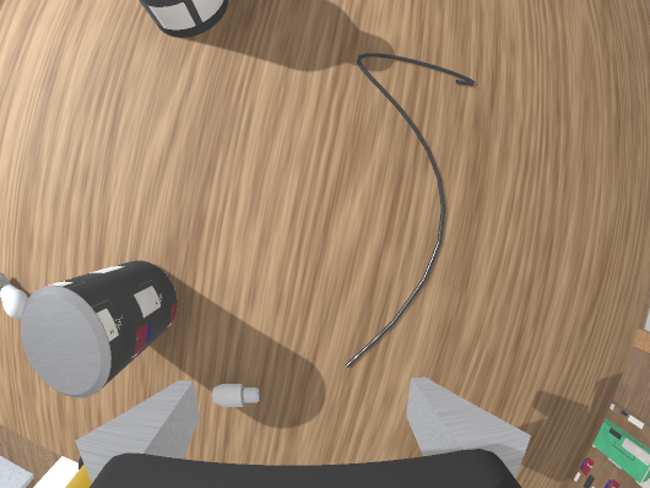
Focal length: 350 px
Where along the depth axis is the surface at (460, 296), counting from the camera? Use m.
0.287
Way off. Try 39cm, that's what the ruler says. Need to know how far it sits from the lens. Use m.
0.39
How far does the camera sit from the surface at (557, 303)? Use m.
0.405
